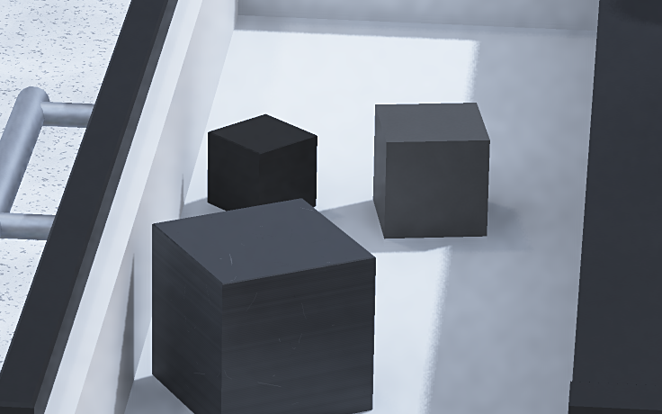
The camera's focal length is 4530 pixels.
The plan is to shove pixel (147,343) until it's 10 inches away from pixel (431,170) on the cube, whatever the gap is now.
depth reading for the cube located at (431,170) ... 56.8 inches
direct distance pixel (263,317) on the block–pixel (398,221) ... 6.1 inches
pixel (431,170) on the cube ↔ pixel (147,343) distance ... 4.9 inches
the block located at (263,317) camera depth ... 51.2 inches
